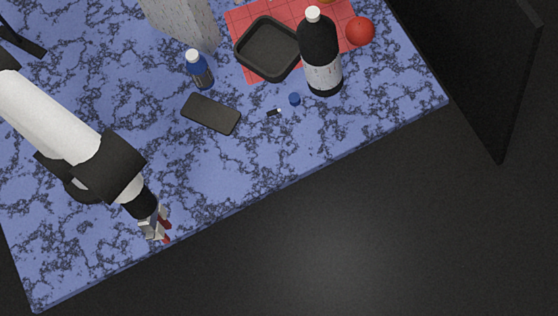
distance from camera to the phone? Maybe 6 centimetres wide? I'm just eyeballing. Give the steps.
Actual size ≈ 6.7 cm
Edge pixels: (205, 126), (216, 101)
Size in pixels = √((216 − 205)² + (126 − 101)²) = 27 px
Focal length ≈ 830 px
Distance = focal length × actual size / size in pixels = 830 × 6.7 / 27 = 206.0 cm
